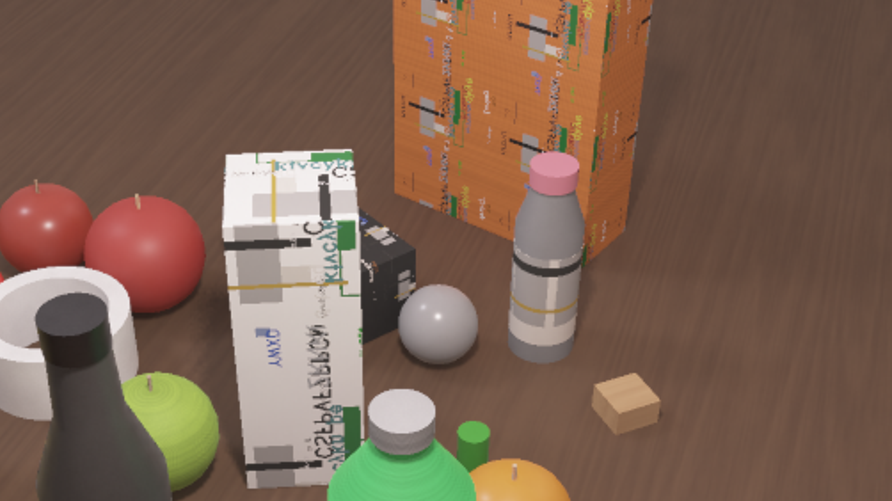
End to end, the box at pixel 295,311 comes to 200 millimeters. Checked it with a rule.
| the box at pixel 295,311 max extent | 200 millimeters. |
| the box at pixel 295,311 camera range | 720 millimeters. |
